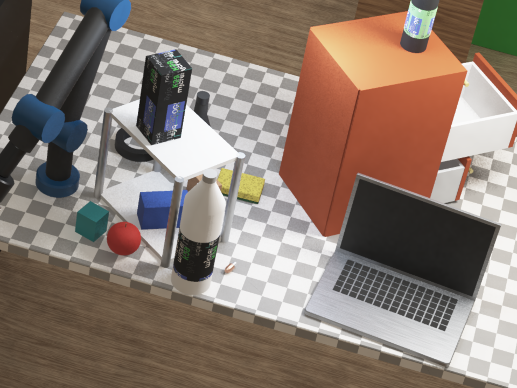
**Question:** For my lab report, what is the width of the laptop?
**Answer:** Around 33 centimeters, I'd say.

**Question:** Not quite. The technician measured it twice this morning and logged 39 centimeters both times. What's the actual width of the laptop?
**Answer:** 39 centimeters wide.

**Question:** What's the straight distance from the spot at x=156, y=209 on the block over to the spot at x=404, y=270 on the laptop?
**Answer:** Straight line: 67 centimeters.

